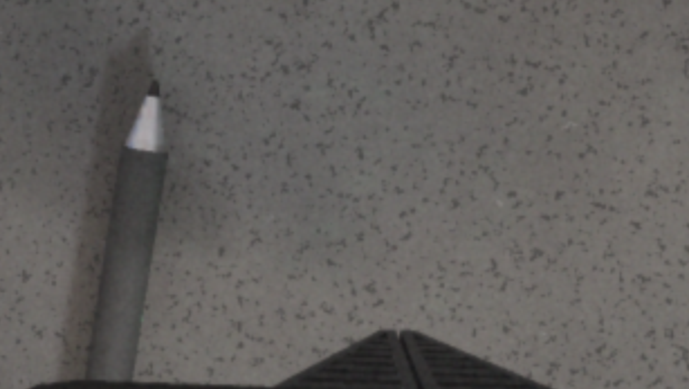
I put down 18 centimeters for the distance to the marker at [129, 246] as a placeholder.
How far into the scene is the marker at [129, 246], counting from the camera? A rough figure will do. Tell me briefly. 19 centimeters from the camera.
